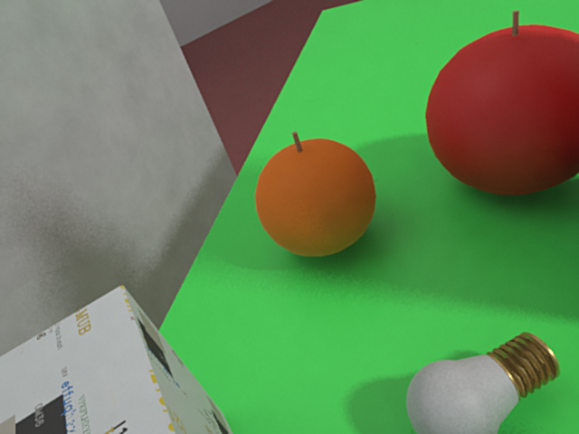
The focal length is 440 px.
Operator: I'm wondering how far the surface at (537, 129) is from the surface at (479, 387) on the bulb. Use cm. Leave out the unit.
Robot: 10.8
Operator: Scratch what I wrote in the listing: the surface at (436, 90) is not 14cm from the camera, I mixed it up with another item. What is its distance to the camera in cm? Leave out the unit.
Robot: 20.9
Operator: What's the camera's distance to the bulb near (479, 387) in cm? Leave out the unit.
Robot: 13.1
